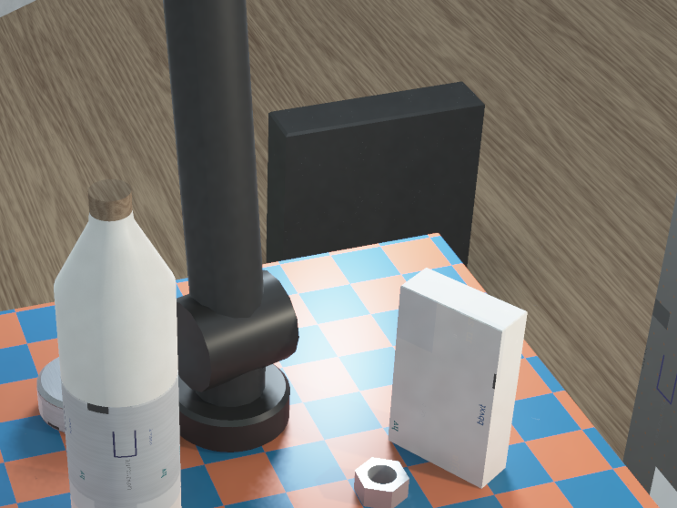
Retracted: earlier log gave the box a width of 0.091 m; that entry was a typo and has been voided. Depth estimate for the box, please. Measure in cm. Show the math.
True size ≈ 10.2 cm
Edge pixels: (394, 369), (516, 387)
Size in pixels = √((516 − 394)² + (387 − 369)²) = 123 px
Focal length ≈ 1560 px
Distance from the camera = focal length × true size ÷ size in pixels = 1560 × 10.2 ÷ 123 = 129.4 cm
